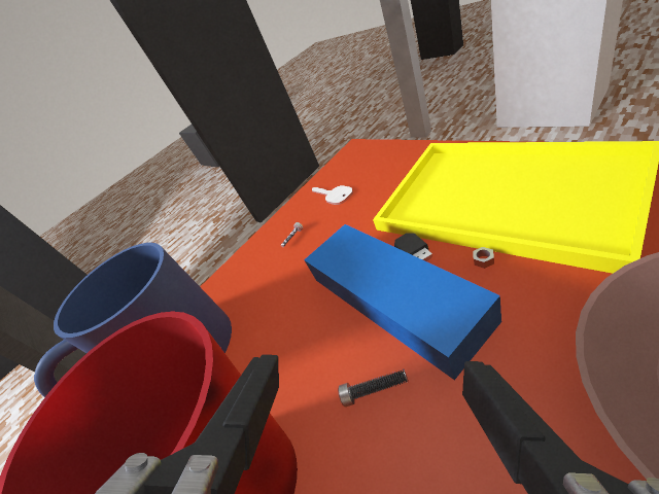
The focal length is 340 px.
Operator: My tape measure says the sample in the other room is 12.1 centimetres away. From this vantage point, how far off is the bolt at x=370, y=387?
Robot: Close to 19.5 centimetres.
